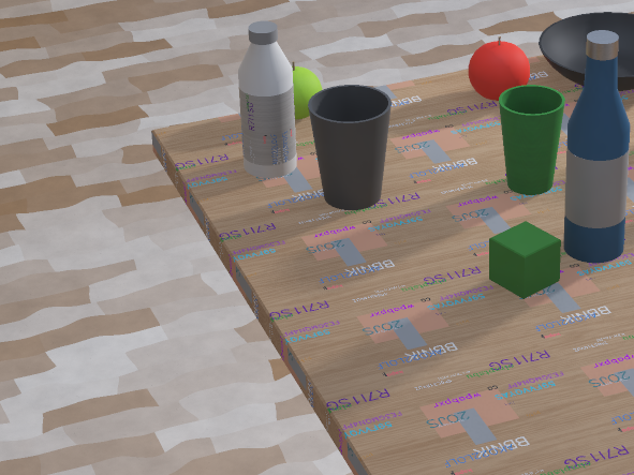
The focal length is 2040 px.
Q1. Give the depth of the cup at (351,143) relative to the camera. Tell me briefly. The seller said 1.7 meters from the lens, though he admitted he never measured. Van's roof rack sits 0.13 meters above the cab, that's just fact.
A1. Close to 2.05 meters.

